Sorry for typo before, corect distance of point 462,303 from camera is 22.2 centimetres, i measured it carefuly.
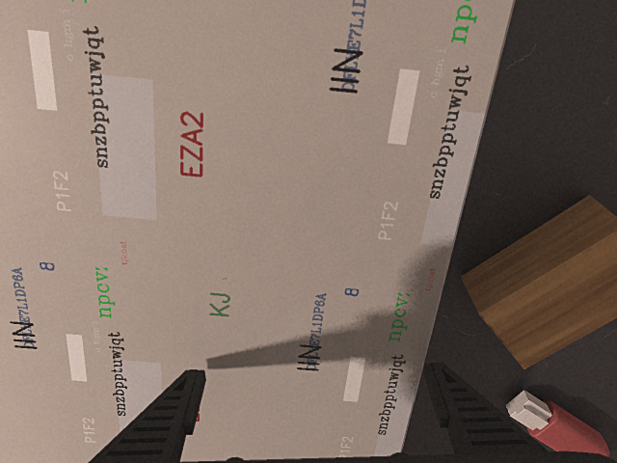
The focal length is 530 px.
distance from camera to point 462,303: 22.2 centimetres
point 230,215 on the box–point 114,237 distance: 3.5 centimetres
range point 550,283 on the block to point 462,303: 4.4 centimetres
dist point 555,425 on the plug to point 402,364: 10.8 centimetres
